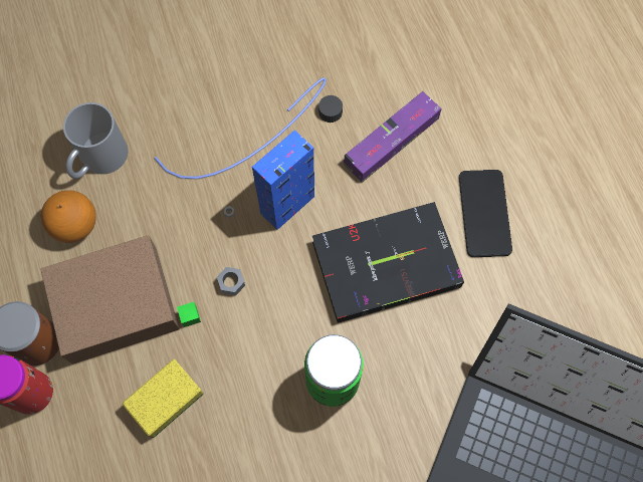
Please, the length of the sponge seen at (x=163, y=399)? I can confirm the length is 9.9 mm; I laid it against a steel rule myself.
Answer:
Roughly 9.9 centimeters. The 9.9 mm figure must have the wrong number or unit.
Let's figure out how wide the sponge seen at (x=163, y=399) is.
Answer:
6.8 centimeters
